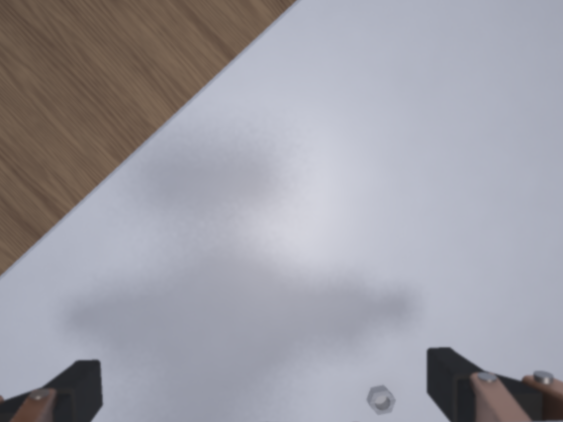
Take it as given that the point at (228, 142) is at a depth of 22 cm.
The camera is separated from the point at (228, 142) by 22 cm.
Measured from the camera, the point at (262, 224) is 22.4 cm away.
